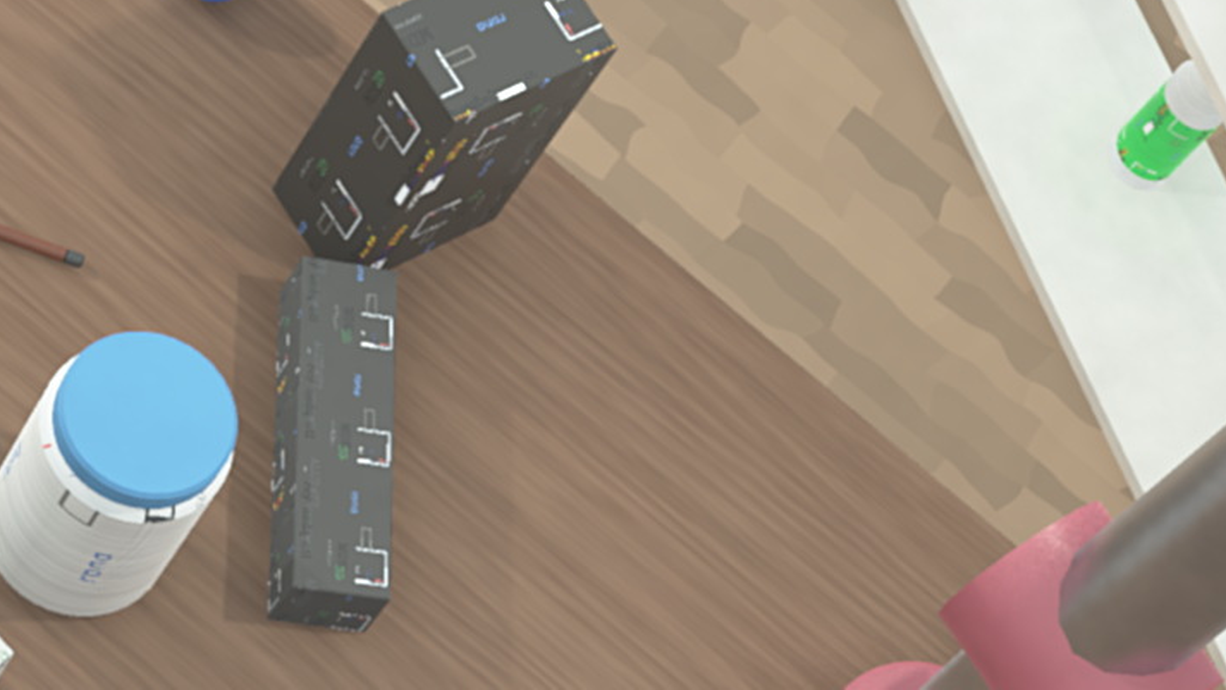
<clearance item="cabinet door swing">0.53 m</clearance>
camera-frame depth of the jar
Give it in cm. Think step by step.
Actual size ≈ 8.7 cm
Edge pixels: (30, 418), (190, 528)
Apparent size = √((190 − 30)² + (528 − 418)²) = 194 px
Focal length ≈ 4260 px
Depth = focal length × actual size ÷ apparent size = 4260 × 8.7 ÷ 194 = 191.0 cm
